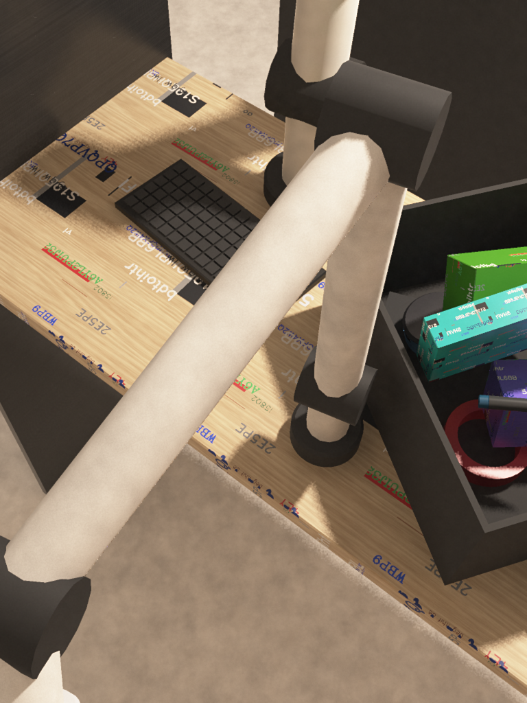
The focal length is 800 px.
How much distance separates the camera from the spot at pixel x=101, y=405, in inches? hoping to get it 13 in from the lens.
Depth: 74.1 in.
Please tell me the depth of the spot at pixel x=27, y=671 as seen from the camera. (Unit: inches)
Estimated at 18.8 in.
